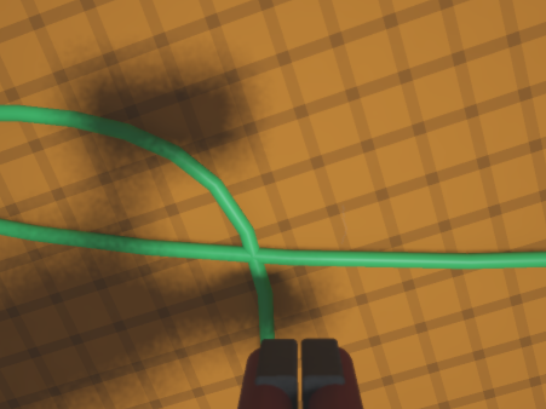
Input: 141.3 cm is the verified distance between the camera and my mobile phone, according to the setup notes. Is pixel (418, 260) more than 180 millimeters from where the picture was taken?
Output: No.
